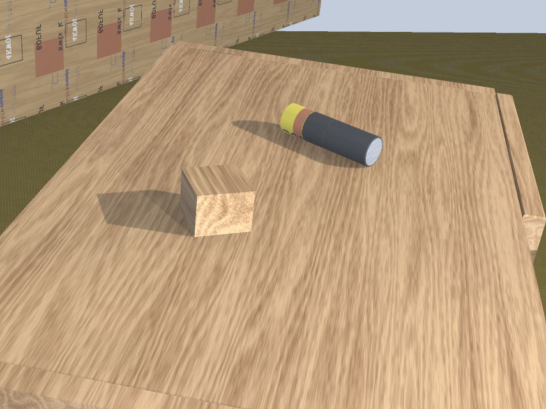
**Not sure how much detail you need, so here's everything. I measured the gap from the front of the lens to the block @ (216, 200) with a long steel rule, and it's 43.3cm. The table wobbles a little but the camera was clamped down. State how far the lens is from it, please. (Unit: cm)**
43.3cm

